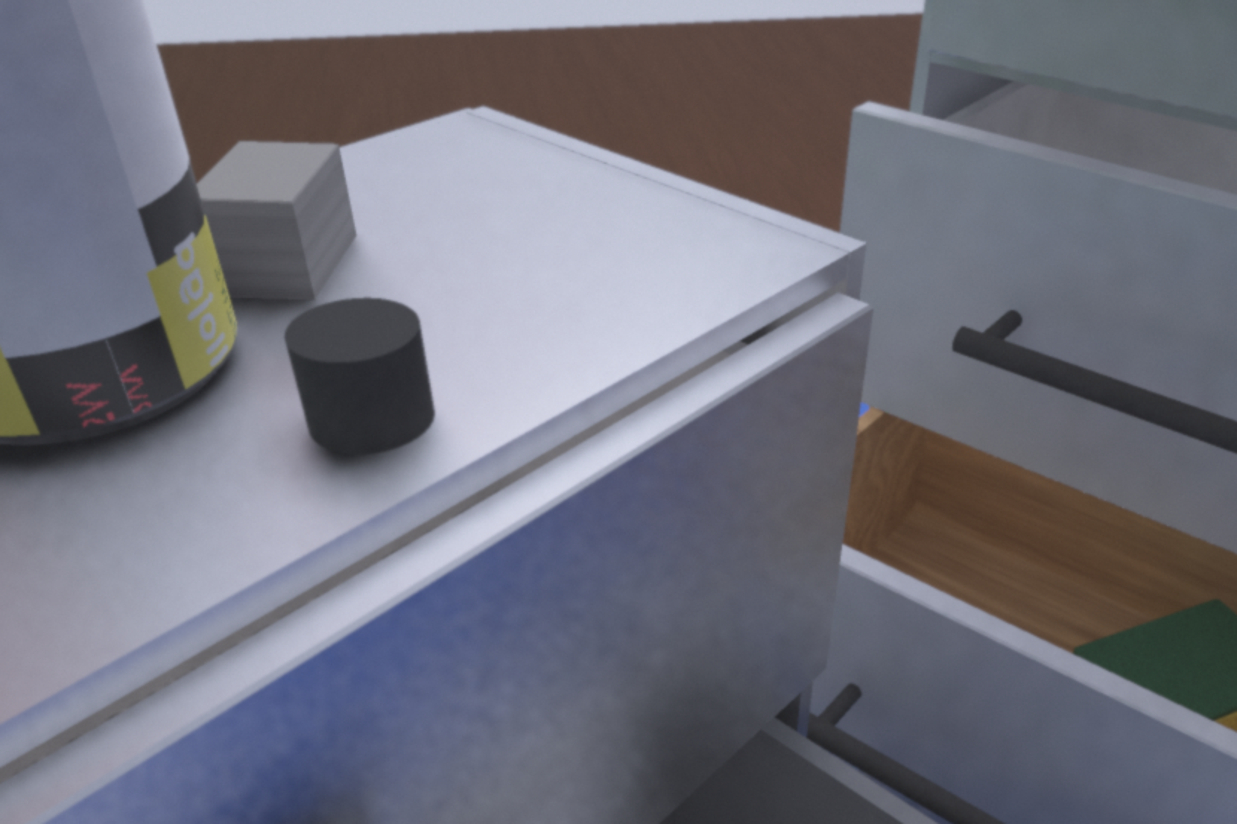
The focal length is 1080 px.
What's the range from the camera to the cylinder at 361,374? Seen from the camera, the cylinder at 361,374 lies at a depth of 20.4 cm.
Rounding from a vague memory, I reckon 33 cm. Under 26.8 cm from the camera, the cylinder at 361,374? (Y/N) Y
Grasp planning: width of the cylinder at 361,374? Width-wise, the cylinder at 361,374 comes in at 2.5 cm.
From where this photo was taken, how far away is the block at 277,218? Along the camera's viewing axis, the block at 277,218 is 25 cm out.
